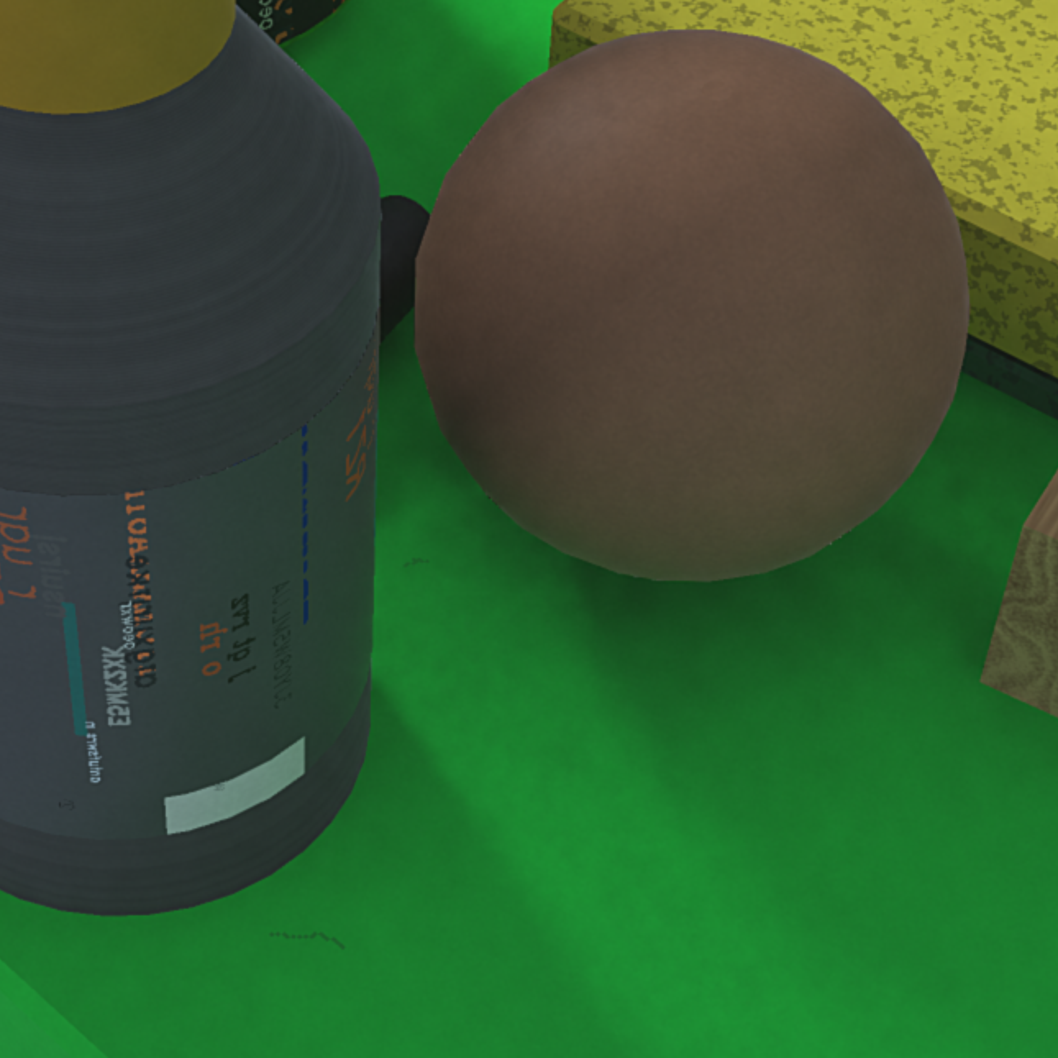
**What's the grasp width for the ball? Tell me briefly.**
About 6.4 cm across.

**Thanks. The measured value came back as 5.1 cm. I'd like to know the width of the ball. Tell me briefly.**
5.1 cm wide.

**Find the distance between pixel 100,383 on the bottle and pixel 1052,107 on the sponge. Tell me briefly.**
Straight line: 13.6 cm.

